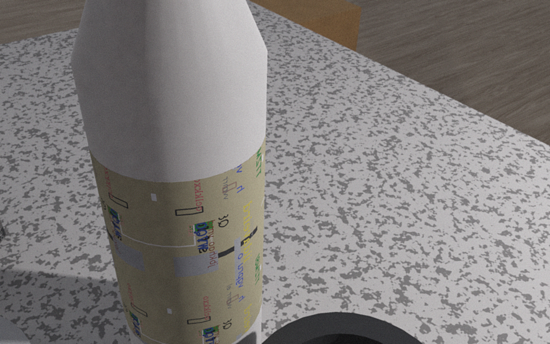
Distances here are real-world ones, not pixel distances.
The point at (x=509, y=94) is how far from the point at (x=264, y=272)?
around 247.4 centimetres
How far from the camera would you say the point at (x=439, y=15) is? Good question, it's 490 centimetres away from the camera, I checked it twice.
490 centimetres
